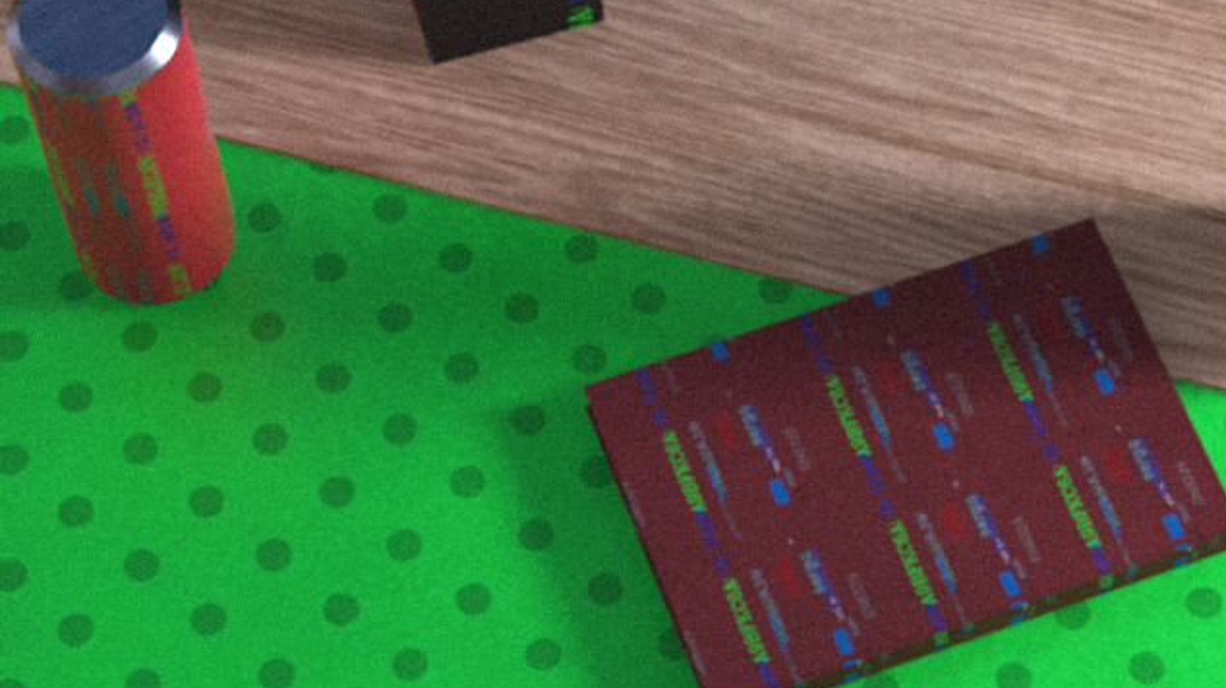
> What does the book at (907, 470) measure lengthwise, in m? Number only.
0.18
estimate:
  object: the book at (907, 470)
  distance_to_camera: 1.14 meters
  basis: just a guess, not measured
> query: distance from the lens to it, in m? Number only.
1.23
